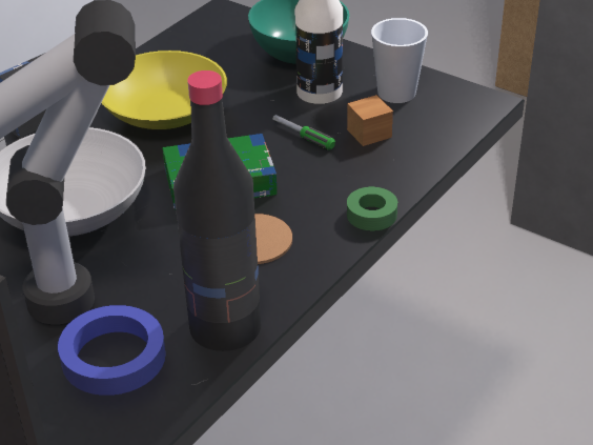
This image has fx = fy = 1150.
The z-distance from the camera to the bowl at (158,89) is 62.1in.
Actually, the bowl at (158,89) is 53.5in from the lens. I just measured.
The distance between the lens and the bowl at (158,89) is 53.5in.
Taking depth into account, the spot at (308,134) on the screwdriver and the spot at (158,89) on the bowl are 8.1in apart.
